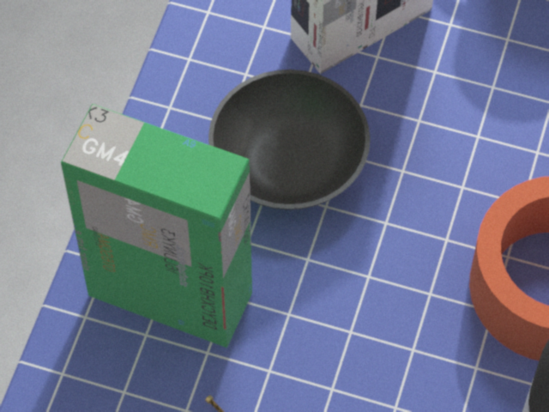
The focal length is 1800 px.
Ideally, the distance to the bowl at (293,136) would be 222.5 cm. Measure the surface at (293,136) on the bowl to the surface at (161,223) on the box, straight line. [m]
0.204 metres
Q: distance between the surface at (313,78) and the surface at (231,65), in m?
0.067 metres
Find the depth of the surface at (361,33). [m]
1.186 metres
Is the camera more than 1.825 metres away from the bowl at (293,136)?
no
